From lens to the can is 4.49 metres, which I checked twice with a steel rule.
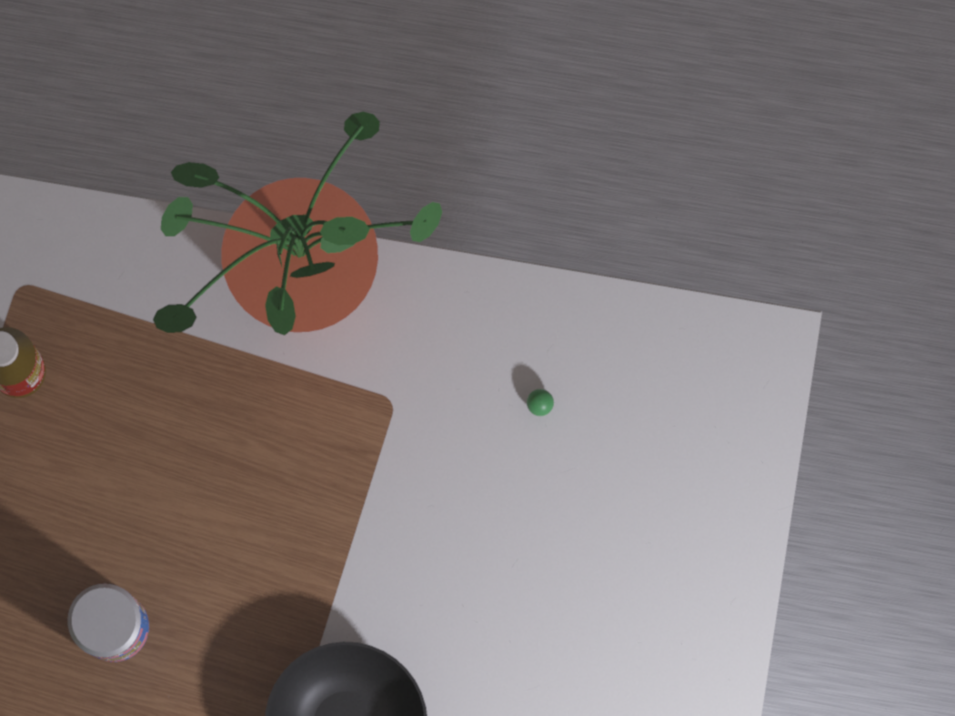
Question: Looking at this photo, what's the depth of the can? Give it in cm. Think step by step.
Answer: Distance ≈ 449.0 cm (given)
There's nothing to calculate: the depth is 449.0 cm.
